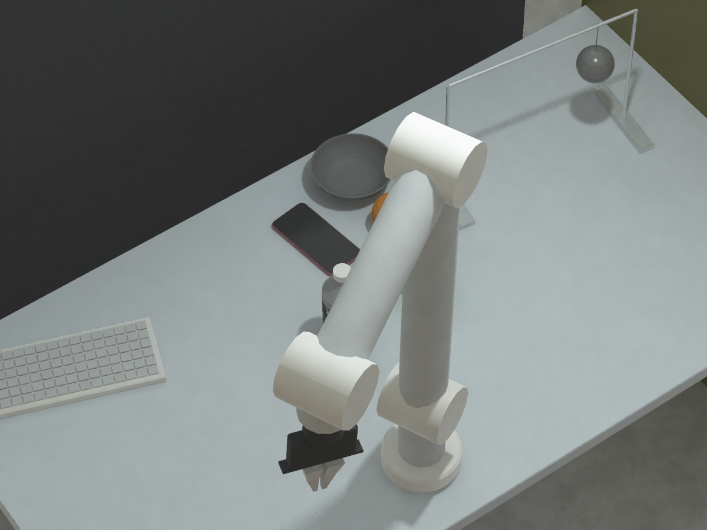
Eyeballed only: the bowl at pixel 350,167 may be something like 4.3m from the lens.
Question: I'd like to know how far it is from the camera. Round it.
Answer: It's about 4.1m away.

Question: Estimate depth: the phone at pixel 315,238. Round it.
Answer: Its depth is about 4m.

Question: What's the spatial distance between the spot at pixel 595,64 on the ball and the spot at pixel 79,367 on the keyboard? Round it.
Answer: My estimate is 1m.

